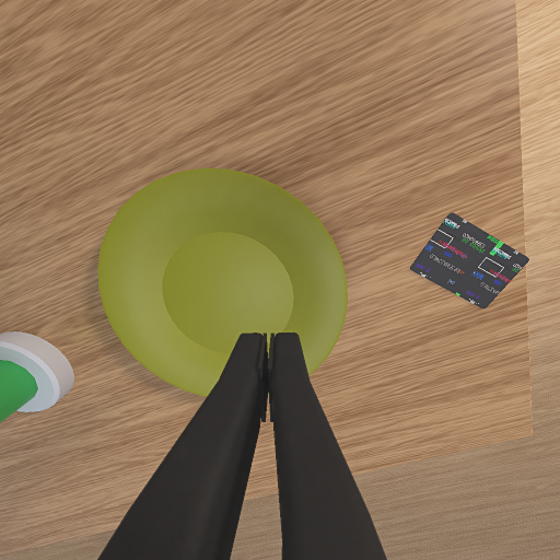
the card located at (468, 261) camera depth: 0.19m
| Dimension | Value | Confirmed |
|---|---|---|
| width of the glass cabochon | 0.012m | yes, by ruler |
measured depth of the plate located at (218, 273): 0.2m
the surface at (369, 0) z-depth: 0.15m
